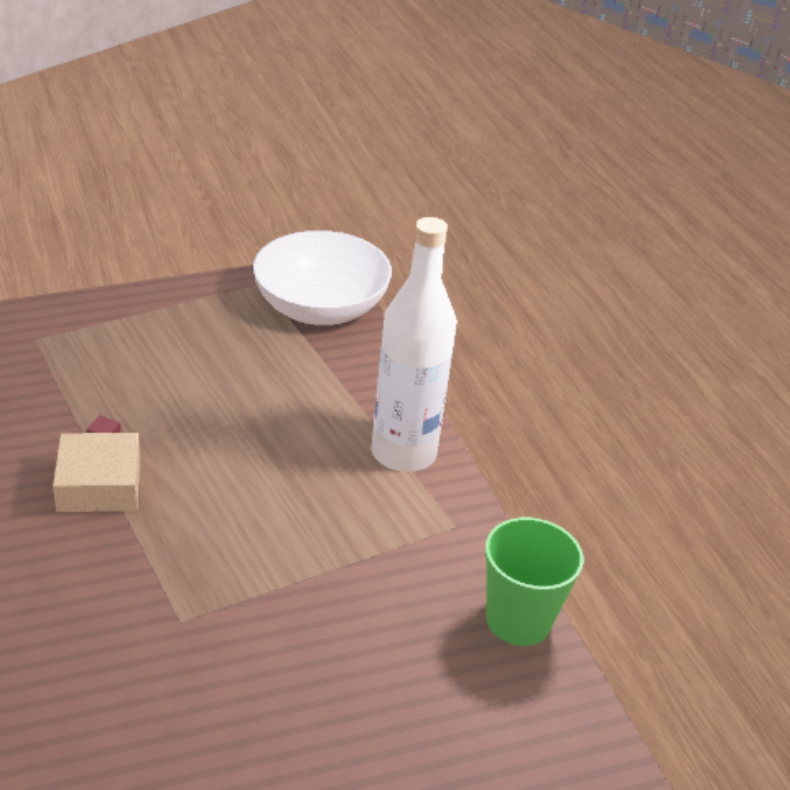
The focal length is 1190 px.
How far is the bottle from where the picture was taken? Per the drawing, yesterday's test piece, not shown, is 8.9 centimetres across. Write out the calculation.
Real size ~ 7.4 cm
Opposite edges: (381, 341), (452, 348)
Size in pixels = sqrt((452 - 381)**2 + (348 - 341)**2) = 71 px
Depth = focal length * real size / size in pixels = 1190 * 7.4 / 71 = 124.0 cm
